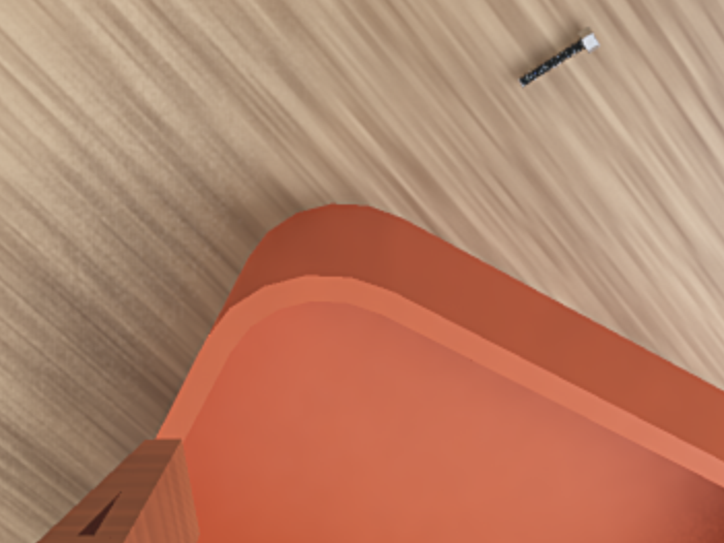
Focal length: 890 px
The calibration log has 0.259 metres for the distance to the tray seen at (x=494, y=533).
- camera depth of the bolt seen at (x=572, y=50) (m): 0.203
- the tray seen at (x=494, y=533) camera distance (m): 0.259
